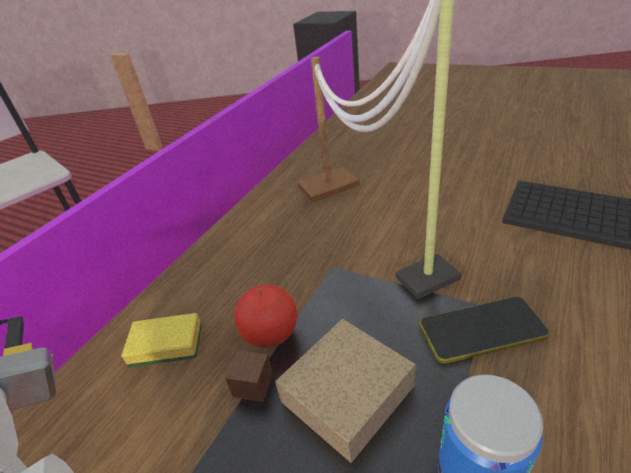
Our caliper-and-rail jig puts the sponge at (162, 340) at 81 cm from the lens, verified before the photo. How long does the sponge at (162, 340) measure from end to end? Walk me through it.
Depth ≈ 81.0 cm (from the question)
Endpoints: (125, 345), (200, 334)
Size in the image = √((200 - 125)² + (345 - 334)²) = 76 px
Focal length ≈ 430 px
Real size = depth · size in the image / focal length = 81.0 · 76 / 430 = 14.3 cm
